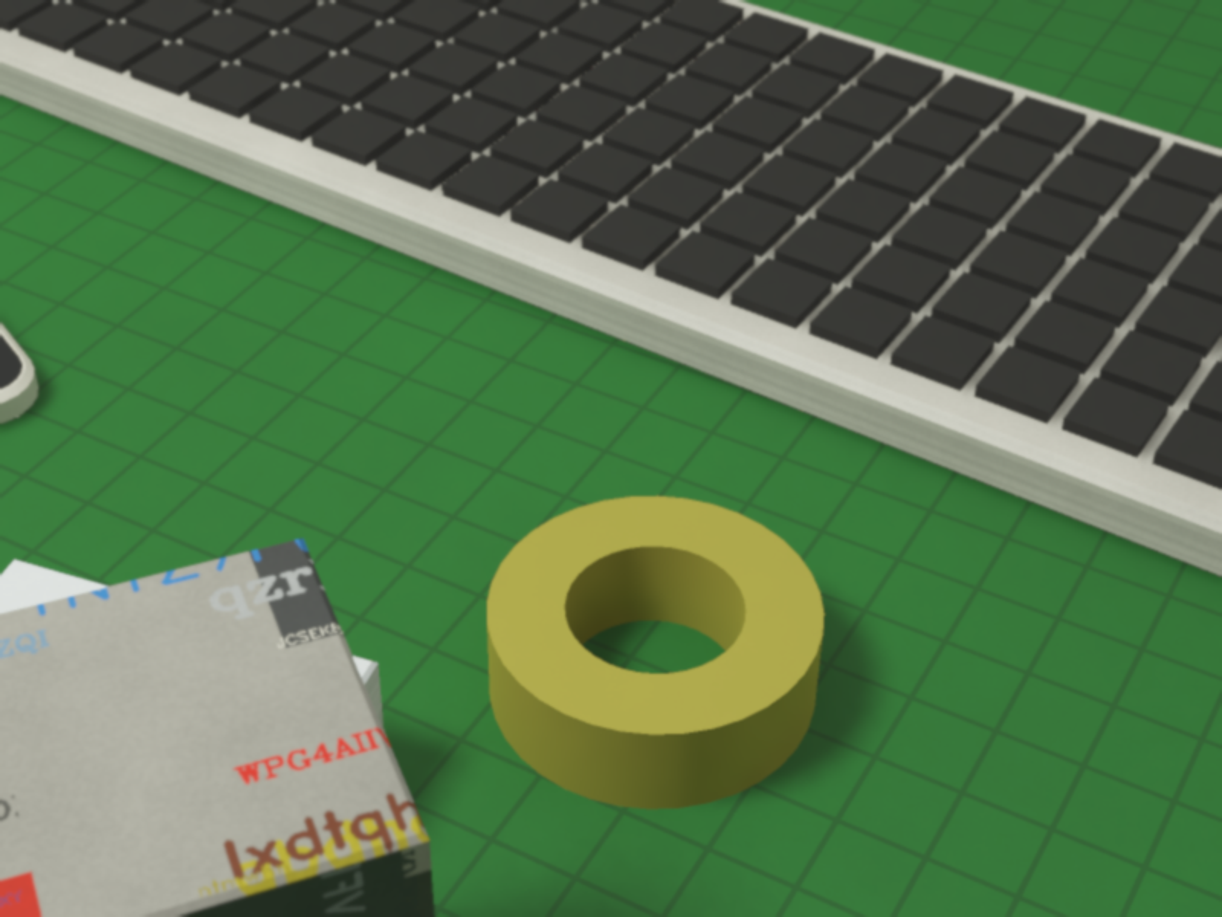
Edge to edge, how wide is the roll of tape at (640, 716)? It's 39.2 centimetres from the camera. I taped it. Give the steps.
Depth ≈ 39.2 cm (as stated)
Edge pixels: (489, 652), (819, 652)
Apparent span = 819 - 489 = 330 px
Focal length ≈ 2060 px
Real span = depth · apparent span / focal length = 39.2 · 330 / 2060 = 6.3 cm
